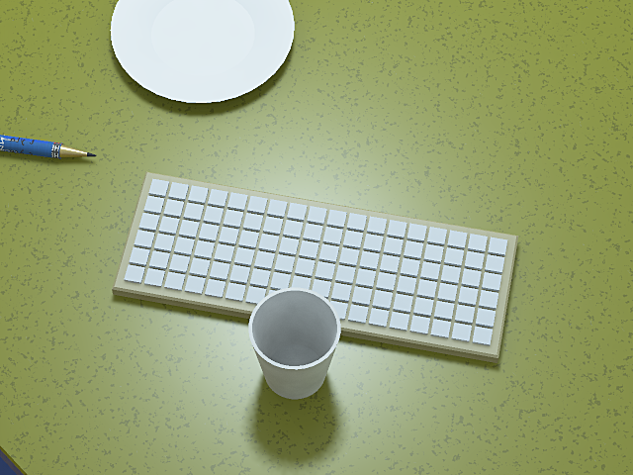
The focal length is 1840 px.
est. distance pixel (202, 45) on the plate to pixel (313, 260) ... 0.3 m.
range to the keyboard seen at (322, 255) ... 1.7 m.
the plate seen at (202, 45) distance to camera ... 1.8 m.
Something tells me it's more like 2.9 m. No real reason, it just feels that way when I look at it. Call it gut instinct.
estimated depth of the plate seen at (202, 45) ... 1.8 m.
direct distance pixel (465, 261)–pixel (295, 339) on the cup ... 0.2 m.
